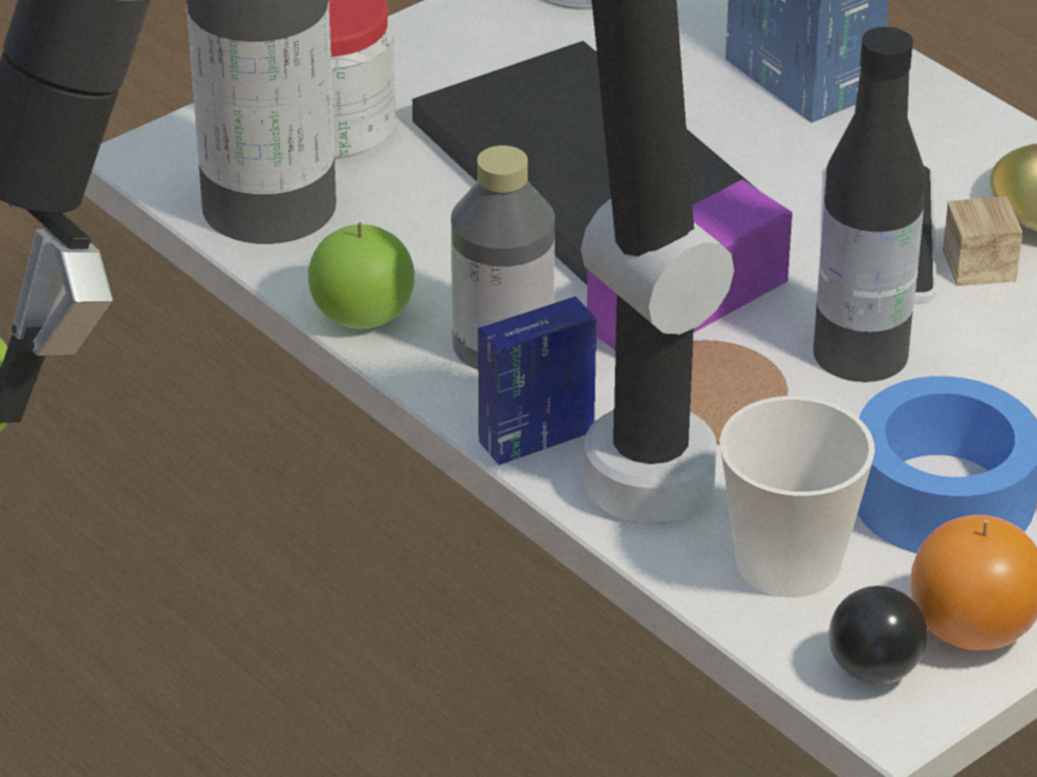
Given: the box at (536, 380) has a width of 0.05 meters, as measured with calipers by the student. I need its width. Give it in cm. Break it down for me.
Physical size = 5.0 cm (given)
Answer: 5.0 cm
